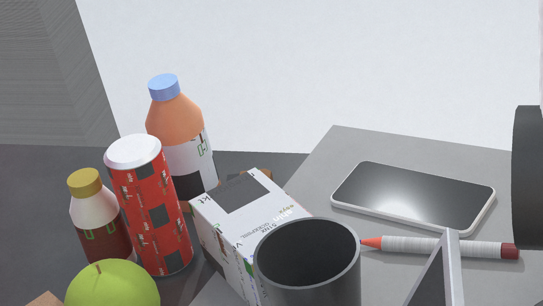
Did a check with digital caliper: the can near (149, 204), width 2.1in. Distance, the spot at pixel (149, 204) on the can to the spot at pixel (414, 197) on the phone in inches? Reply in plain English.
Going straight from the spot at pixel (149, 204) on the can to the spot at pixel (414, 197) on the phone covers 10.2in.
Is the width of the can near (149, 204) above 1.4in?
yes
